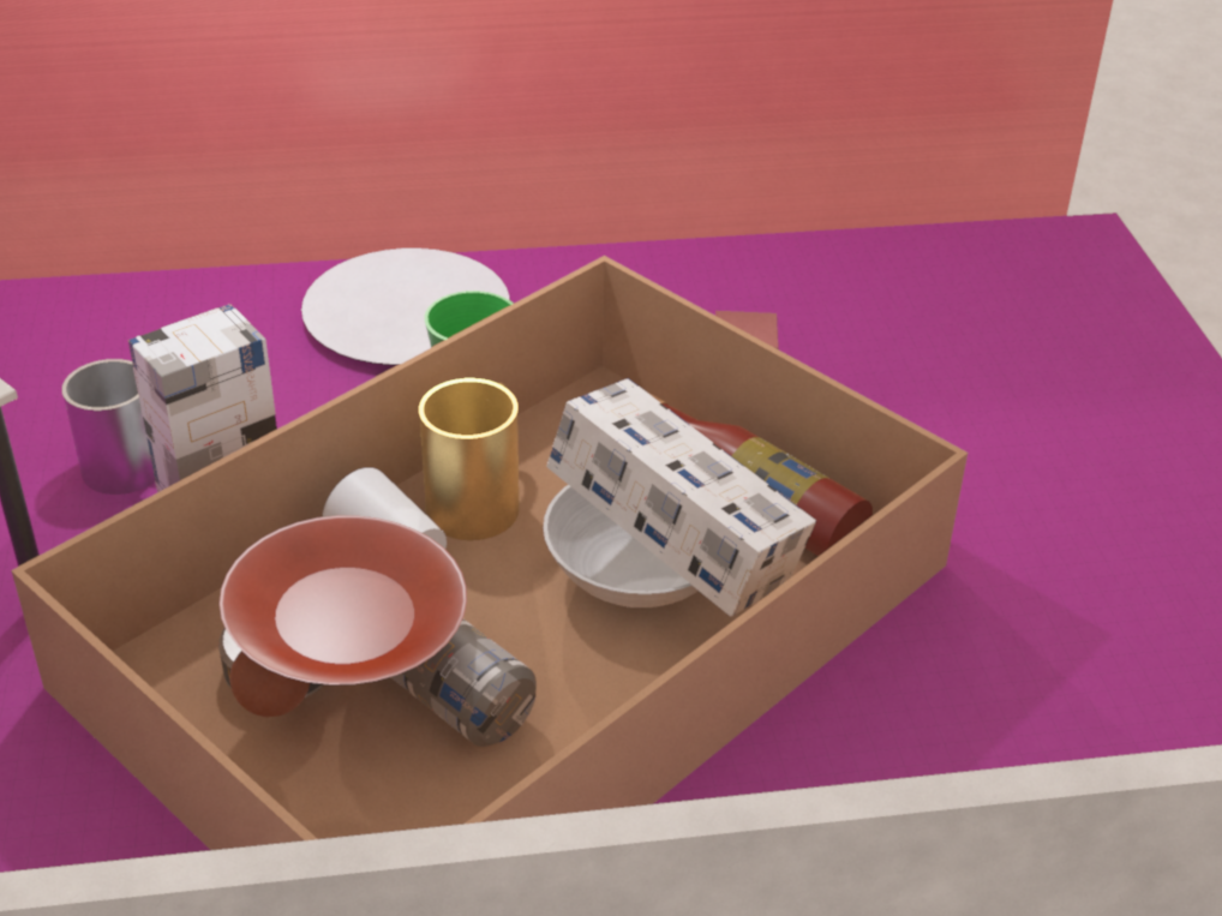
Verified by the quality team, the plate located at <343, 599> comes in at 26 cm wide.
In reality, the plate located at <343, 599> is 26 cm wide.
